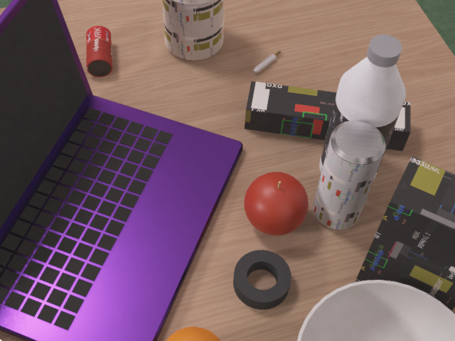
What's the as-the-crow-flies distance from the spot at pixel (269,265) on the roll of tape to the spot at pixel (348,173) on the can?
~13.1 cm
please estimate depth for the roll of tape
~70.1 cm
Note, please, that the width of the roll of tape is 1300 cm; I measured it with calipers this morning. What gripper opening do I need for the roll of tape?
It looks closer to 5.9 cm, so I'd double-check that 1300 cm.
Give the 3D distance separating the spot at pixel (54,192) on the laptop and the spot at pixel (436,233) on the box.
~41.1 cm
